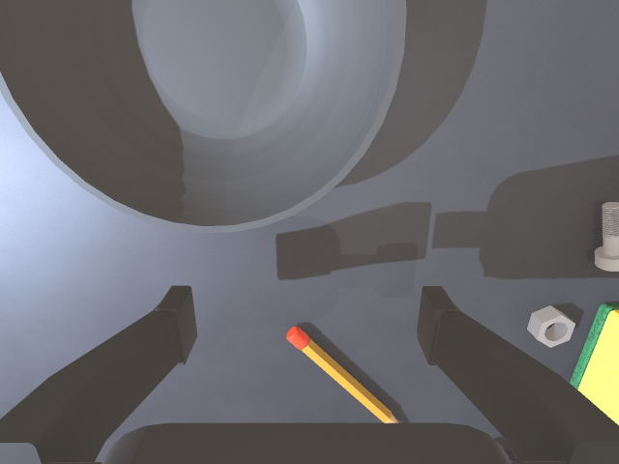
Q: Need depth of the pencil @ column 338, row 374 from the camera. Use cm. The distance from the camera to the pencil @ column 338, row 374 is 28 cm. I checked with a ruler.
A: 28 cm
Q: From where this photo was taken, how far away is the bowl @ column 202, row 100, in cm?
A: 21.1 cm
